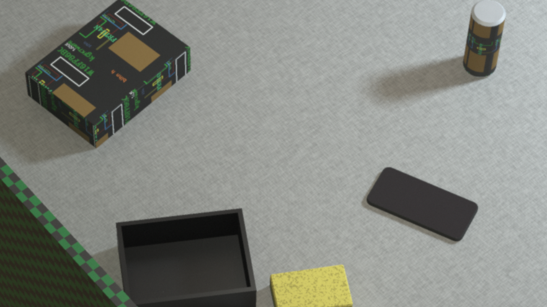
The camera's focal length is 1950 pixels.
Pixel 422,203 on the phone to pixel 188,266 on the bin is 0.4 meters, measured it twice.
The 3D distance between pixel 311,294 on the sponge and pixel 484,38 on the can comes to 0.55 meters.
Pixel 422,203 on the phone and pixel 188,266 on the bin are 0.4 meters apart.
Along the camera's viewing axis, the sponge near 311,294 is 3.06 meters out.
